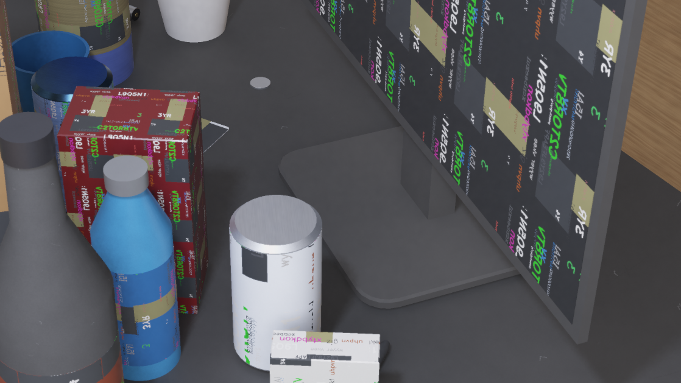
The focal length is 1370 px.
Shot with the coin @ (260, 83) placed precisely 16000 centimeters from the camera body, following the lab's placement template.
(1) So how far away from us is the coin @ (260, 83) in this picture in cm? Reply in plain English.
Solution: I think there's been a mix-up: it looks like 133.6 centimeters, not 16000 centimeters.
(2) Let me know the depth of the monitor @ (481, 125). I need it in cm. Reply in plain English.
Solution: 99.4 centimeters.
